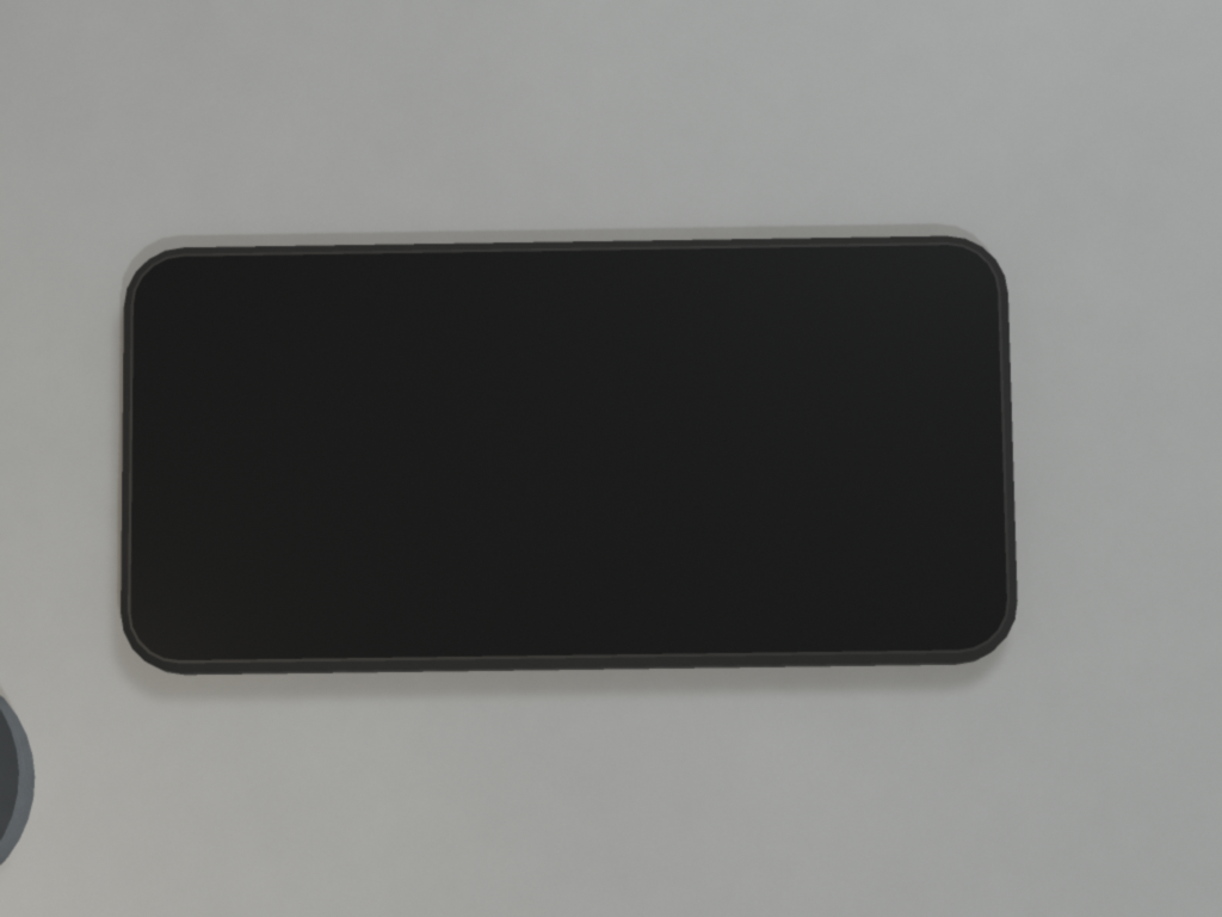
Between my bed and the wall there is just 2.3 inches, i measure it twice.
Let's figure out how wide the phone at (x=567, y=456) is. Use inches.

3 inches

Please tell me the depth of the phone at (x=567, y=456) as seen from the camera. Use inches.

22.7 inches

